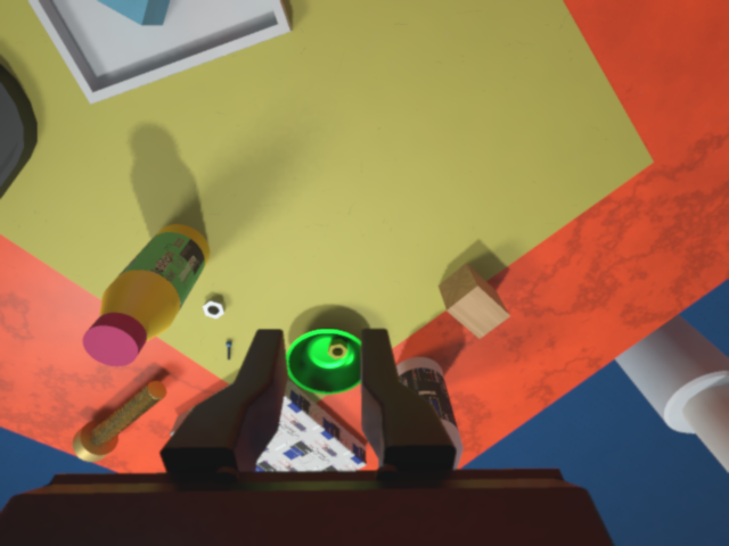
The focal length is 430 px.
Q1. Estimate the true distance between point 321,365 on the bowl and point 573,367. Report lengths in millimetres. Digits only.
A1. 254

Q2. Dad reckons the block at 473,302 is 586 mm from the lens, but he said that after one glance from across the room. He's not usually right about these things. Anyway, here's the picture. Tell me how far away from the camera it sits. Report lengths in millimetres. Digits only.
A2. 342

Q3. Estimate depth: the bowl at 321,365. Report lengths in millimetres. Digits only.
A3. 414

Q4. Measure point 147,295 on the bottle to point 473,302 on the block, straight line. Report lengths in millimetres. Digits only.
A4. 234

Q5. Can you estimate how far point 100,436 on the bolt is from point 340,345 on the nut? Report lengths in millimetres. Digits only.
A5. 257

